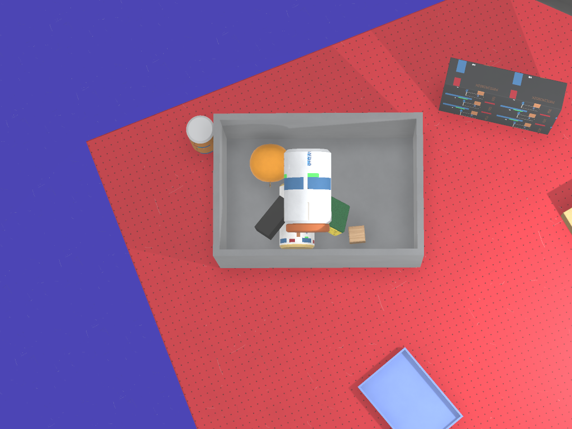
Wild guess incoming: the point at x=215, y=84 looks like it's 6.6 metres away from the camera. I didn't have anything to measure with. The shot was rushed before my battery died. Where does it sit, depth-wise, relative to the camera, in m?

Around 5 metres

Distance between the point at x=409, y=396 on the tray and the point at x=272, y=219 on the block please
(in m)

Around 0.4 metres

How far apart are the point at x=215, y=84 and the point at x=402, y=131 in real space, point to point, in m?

Around 1.1 metres

